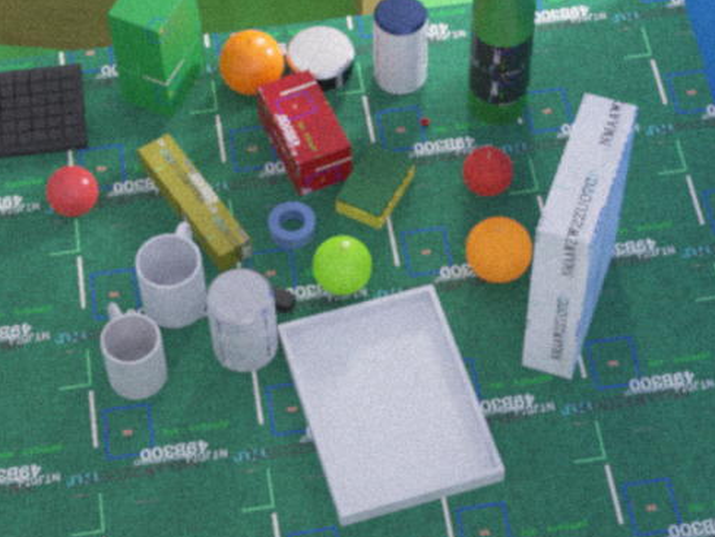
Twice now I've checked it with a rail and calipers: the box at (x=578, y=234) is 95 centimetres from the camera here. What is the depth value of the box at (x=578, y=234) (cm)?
95 centimetres.
